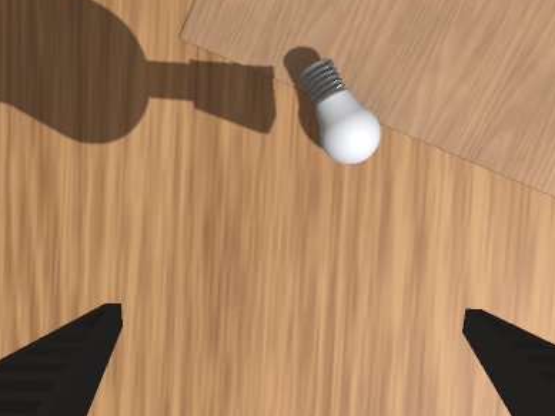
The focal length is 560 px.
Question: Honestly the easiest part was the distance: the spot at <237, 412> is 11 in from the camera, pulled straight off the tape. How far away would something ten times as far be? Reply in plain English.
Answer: It works out to 110 in.

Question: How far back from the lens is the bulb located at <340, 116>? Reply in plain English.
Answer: 10 in.

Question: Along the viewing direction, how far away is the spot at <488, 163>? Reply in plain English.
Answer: The camera is 10 in from the spot at <488, 163>.

